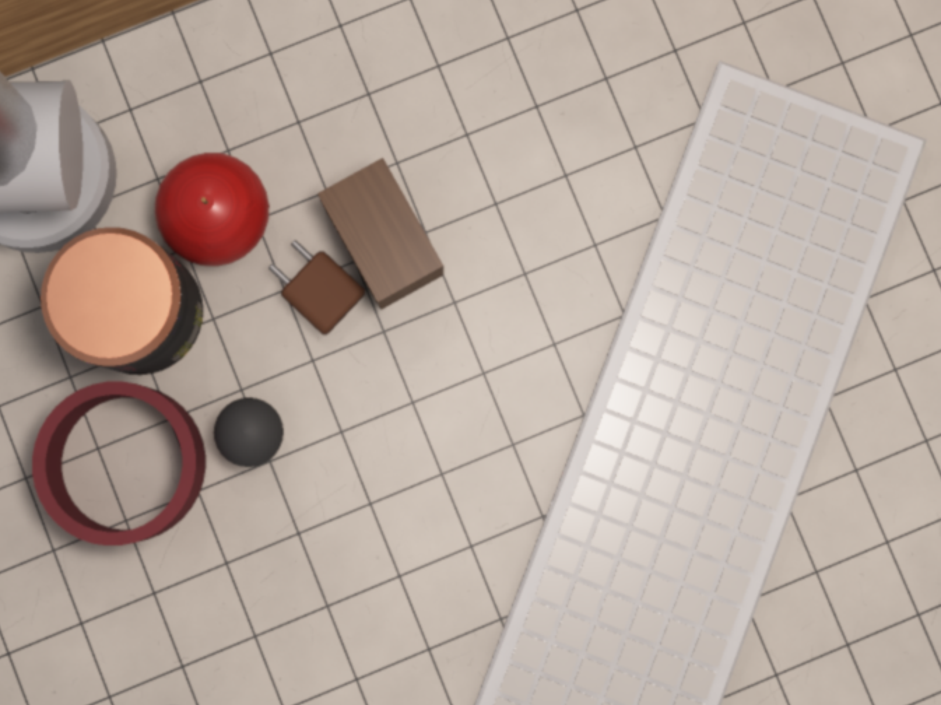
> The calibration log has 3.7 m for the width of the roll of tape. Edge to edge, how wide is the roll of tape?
That 3.7 m doesn't fit this picture. I'd estimate 3.7 inches.
